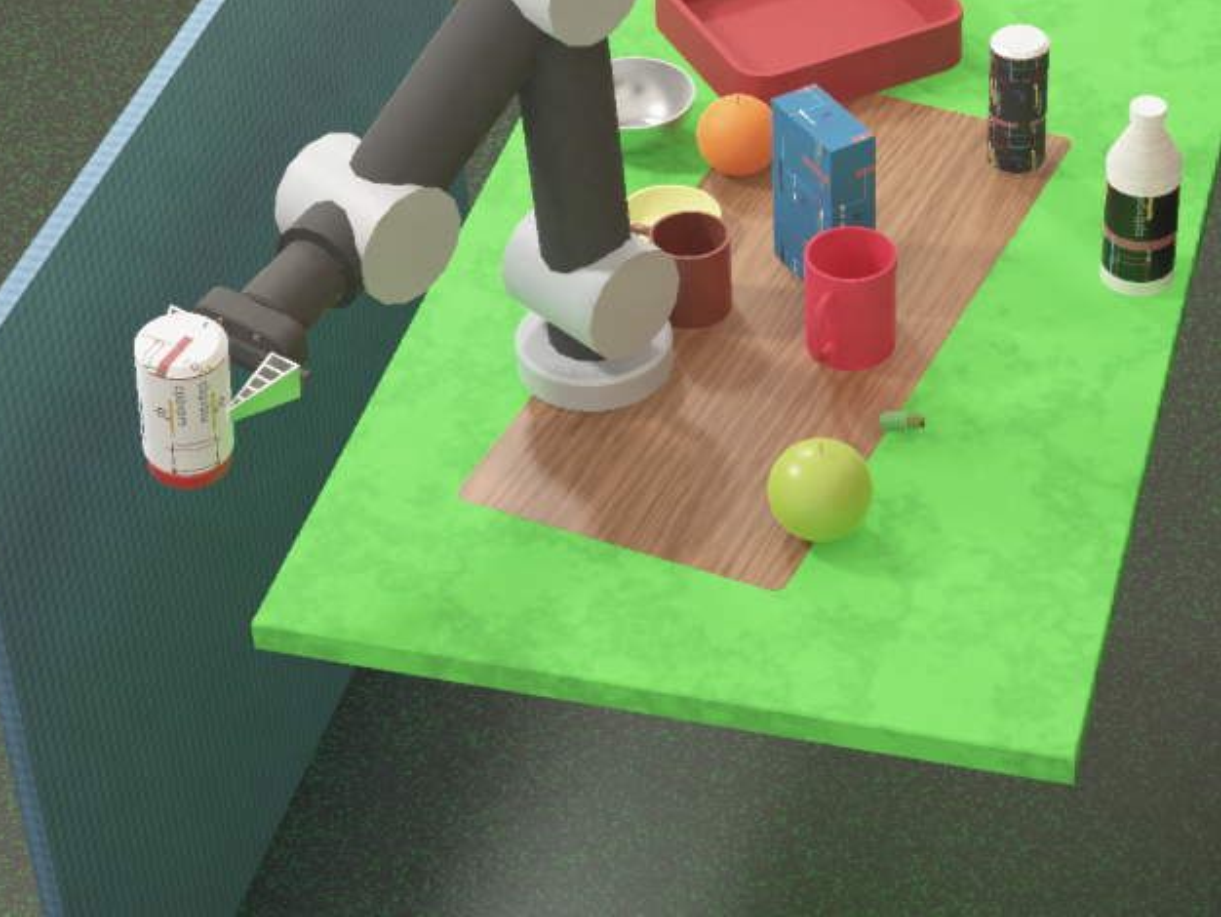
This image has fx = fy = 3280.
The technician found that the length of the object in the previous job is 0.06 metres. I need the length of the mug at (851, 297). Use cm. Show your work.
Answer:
Distance from the camera ≈ 278.3 cm
Opposite edges: (851, 227), (851, 369)
Size in the image = 369 − 227 = 142 px
Actual size = distance from the camera × size in the image / focal length = 278.3 × 142 / 3280 = 12.0 cm
